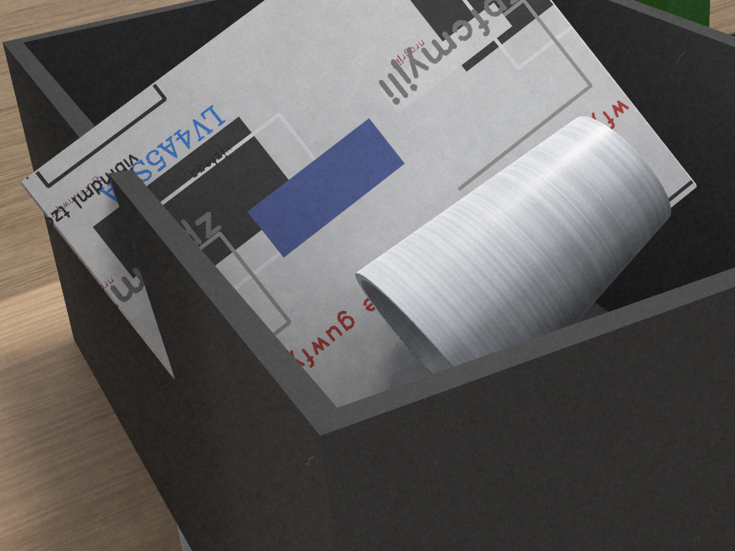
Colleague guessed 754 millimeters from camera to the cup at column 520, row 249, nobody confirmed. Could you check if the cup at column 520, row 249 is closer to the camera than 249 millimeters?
no

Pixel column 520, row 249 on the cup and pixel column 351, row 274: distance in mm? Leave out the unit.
79

